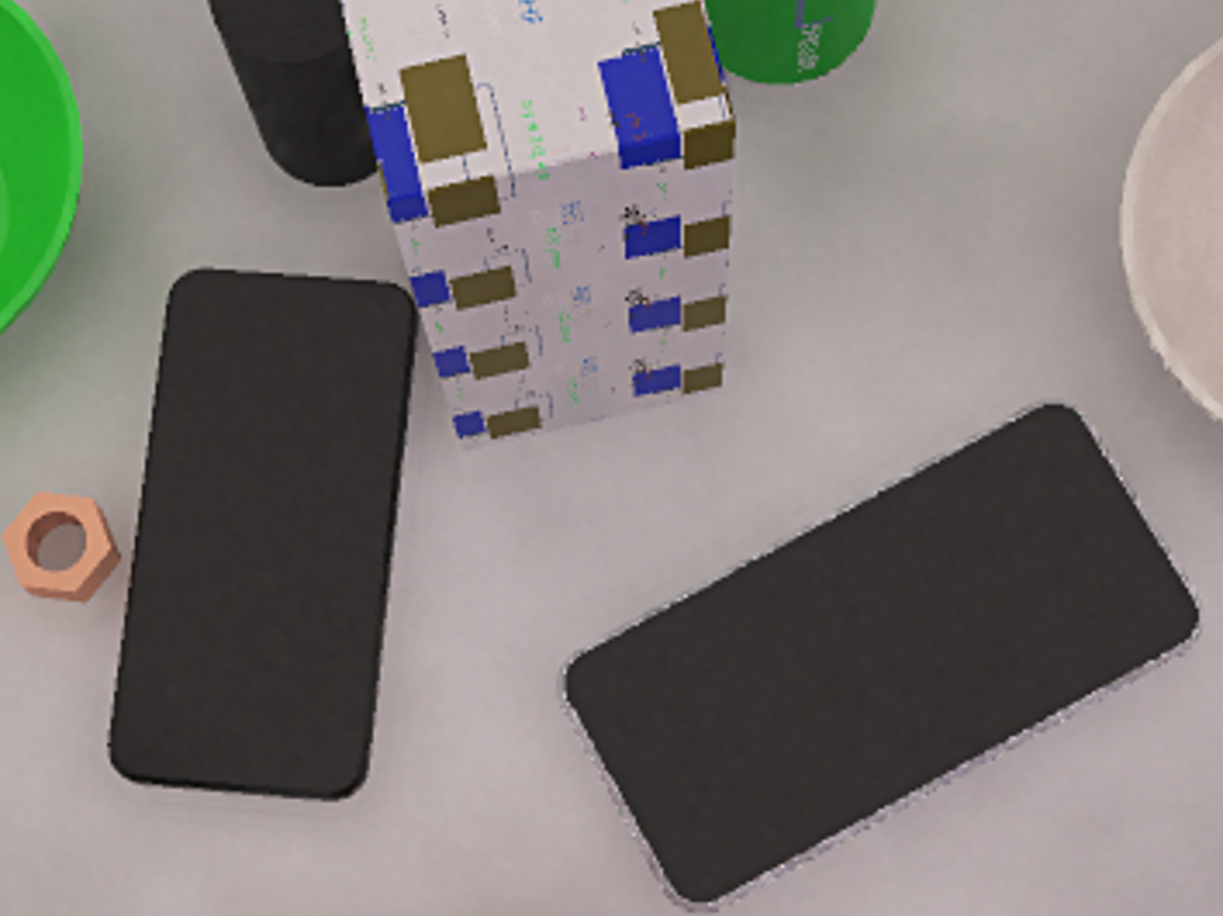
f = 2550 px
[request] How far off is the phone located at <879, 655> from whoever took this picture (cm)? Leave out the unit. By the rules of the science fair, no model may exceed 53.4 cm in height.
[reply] 66.3
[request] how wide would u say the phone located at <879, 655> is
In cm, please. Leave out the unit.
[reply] 7.7
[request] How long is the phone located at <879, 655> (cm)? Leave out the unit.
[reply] 15.7
